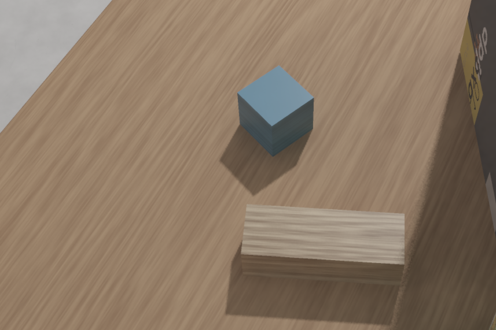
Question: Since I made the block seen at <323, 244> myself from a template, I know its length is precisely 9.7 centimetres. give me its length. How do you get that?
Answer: Real size = 9.7 cm (given)
So the length is 9.7 cm.
